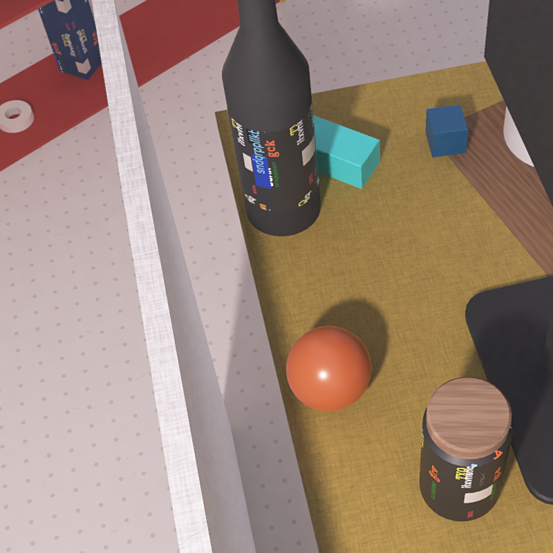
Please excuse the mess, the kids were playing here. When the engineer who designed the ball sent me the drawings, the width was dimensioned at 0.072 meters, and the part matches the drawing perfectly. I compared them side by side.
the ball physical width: 0.072 meters.
